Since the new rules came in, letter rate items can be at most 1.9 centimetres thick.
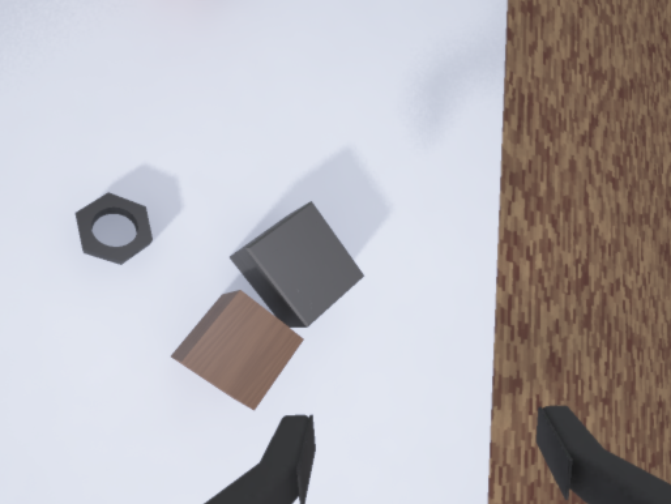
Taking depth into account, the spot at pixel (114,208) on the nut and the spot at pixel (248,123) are 8.1 centimetres apart.
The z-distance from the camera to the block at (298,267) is 21.1 centimetres.
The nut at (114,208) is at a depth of 20.3 centimetres.
